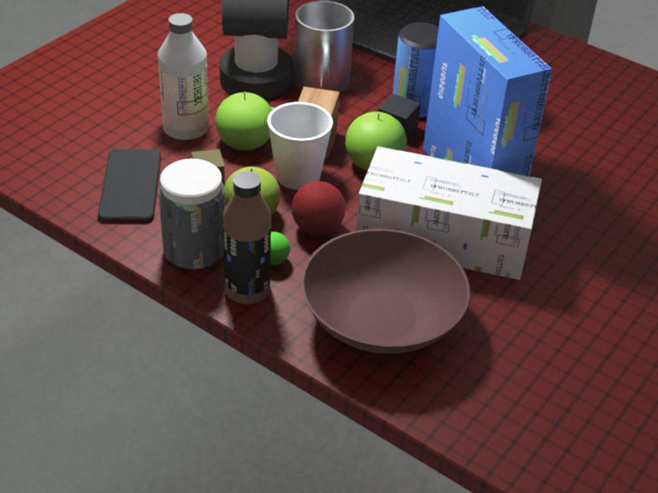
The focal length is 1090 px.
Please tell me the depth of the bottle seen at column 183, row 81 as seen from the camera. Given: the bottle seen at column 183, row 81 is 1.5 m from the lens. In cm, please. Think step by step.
Distance: about 150.0 cm (as stated)
There's nothing to calculate: the depth is 150.0 cm.
